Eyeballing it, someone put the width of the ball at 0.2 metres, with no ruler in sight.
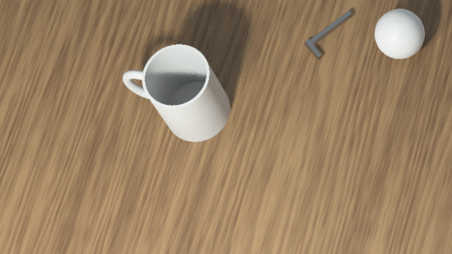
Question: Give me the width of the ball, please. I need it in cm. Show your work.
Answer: Depth: about 201.9 cm
Opposite edges: (375, 34), (424, 34)
Apparent size = 424 - 375 = 49 px
Focal length: about 1800 px
Real size = depth * apparent size / focal length = 201.9 * 49 / 1800 = 5.5 cm
